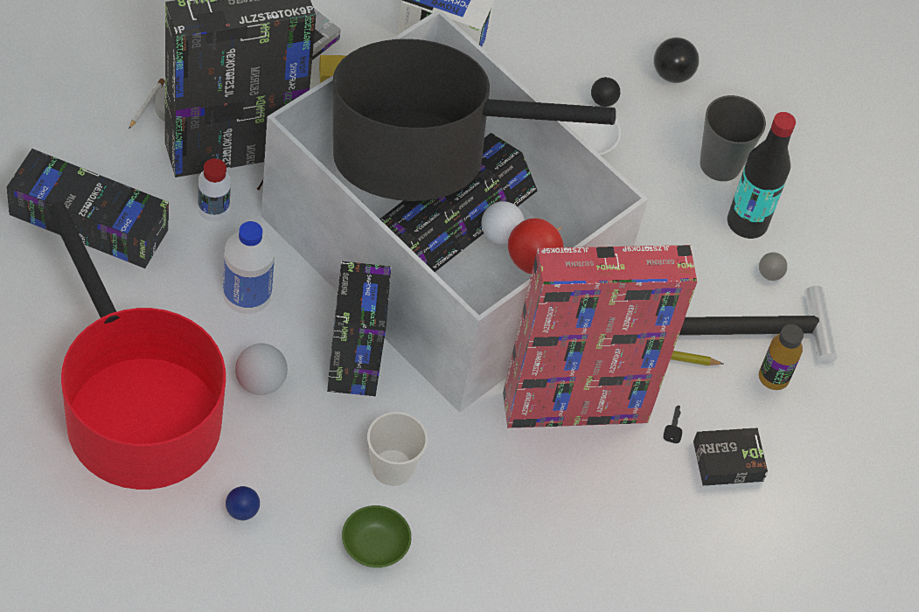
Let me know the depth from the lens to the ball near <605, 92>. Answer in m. 3.25 m
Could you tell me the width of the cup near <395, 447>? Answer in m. 0.08 m
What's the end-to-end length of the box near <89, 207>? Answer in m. 0.21 m
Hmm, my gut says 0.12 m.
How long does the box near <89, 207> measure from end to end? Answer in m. 0.21 m
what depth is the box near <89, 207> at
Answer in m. 2.97 m
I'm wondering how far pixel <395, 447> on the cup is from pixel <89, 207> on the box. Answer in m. 0.52 m
